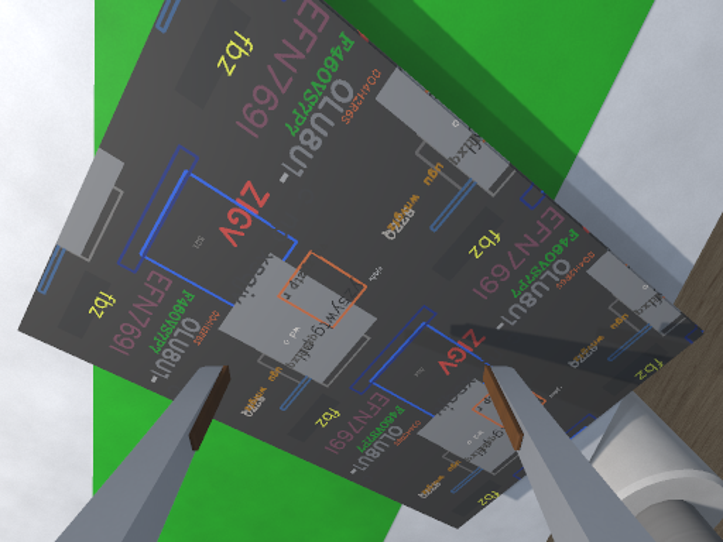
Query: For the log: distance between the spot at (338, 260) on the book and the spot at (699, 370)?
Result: approximately 1407 mm
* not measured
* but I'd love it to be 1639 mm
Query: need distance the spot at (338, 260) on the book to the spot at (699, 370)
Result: approximately 1407 mm
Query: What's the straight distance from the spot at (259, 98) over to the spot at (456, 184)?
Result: approximately 75 mm
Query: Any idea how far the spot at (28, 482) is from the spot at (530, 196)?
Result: approximately 331 mm
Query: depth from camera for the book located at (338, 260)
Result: approximately 150 mm
